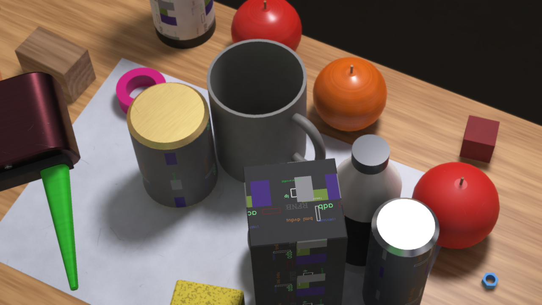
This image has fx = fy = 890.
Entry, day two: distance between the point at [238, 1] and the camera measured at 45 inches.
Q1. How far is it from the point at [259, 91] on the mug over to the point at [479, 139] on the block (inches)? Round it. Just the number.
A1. 7

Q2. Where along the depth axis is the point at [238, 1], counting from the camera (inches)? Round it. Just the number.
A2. 45

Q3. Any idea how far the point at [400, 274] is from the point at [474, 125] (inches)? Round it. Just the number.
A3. 7

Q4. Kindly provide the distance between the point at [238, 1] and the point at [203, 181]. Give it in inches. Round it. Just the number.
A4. 20

